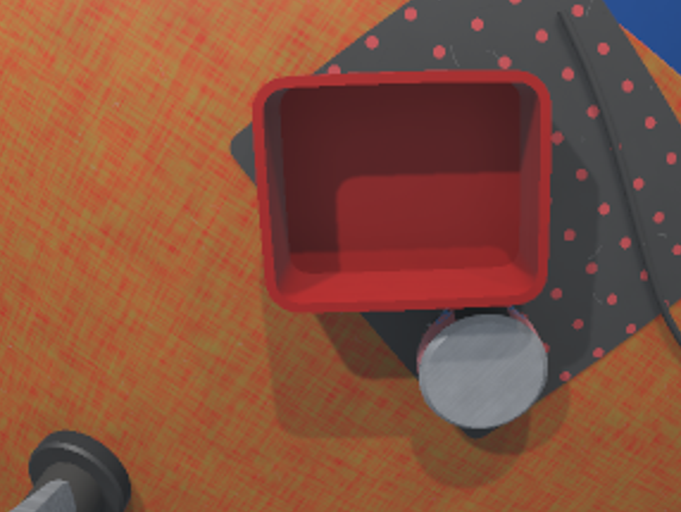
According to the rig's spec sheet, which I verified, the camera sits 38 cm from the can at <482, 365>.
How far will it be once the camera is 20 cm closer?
18 cm

